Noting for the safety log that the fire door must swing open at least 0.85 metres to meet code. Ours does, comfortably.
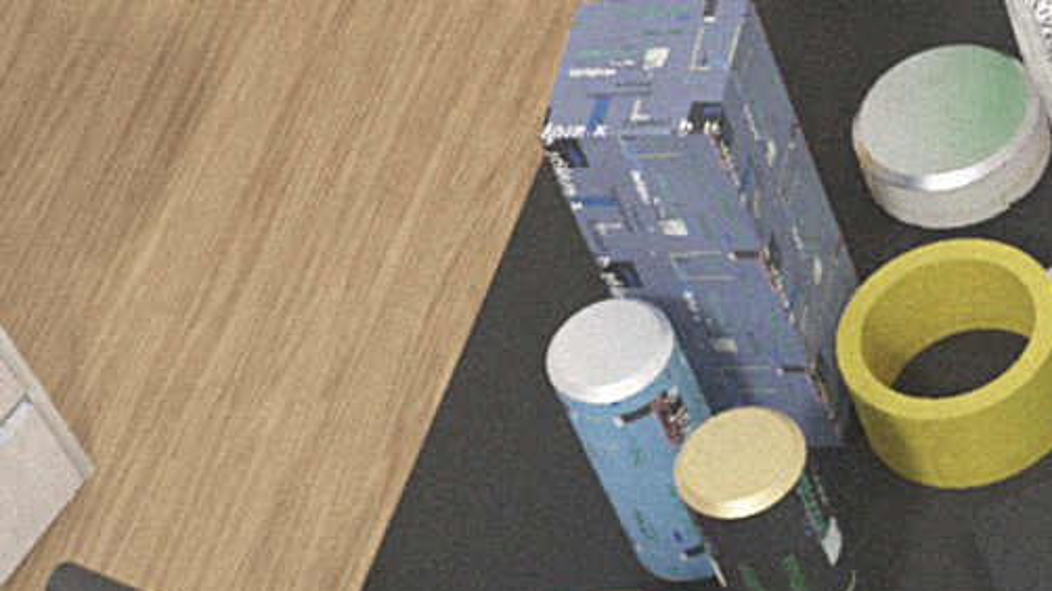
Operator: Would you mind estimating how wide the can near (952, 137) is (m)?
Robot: Approx. 0.08 metres.
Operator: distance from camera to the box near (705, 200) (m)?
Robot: Approx. 1.52 metres.
